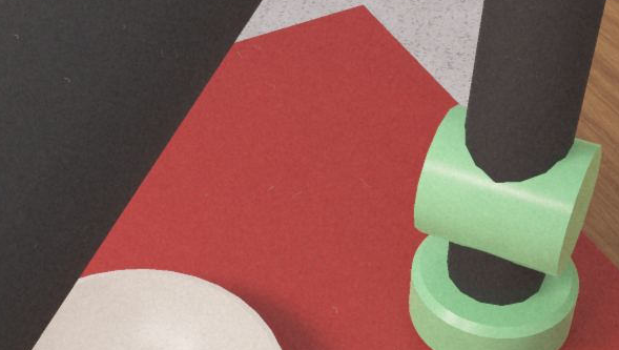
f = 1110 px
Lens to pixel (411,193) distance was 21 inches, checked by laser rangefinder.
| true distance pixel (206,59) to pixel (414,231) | 15 inches |
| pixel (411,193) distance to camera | 21 inches |
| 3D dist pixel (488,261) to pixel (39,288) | 13 inches |
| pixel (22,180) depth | 4 inches |
